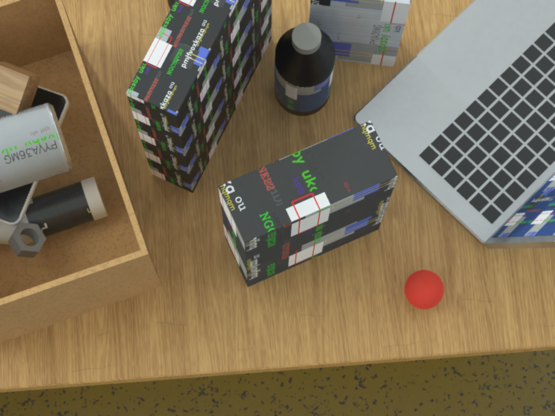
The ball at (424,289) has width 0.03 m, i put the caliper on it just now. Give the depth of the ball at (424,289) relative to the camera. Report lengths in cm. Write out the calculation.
Actual size = 3.0 cm (as stated)
Opposite edges: (410, 303), (438, 275)
Apparent size = sqrt((438 - 410)^2 + (303 - 275)^2) = 40 px
Focal length: about 1320 px
Depth = focal length * actual size / apparent size = 1320 * 3.0 / 40 = 99.0 cm
